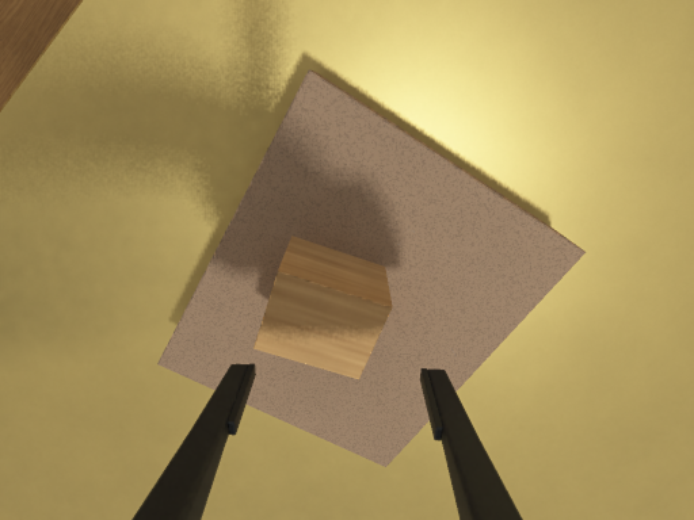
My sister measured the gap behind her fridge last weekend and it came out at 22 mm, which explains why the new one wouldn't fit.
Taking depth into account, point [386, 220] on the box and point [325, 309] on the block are 57 mm apart.
